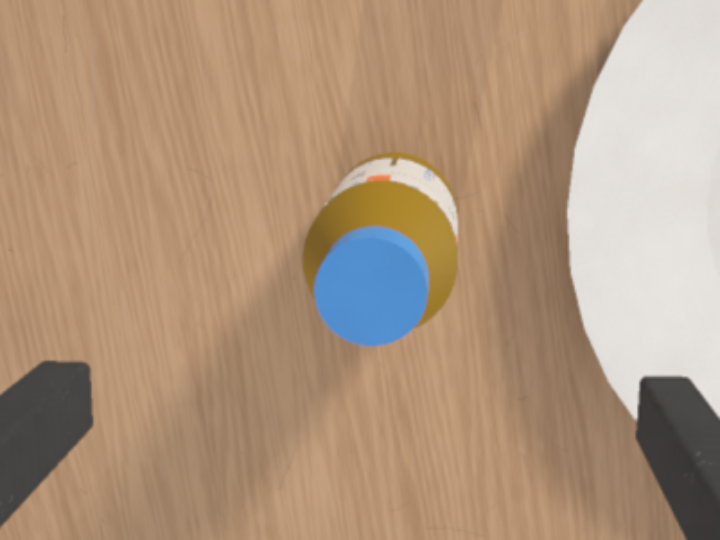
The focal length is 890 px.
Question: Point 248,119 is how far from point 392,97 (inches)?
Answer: 2.1 inches

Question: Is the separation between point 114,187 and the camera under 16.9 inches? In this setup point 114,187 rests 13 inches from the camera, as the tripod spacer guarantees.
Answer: yep

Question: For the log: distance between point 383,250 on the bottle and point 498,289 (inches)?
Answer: 4.3 inches

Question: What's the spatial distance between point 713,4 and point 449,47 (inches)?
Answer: 3.5 inches

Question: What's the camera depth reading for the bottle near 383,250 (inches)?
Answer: 8.9 inches

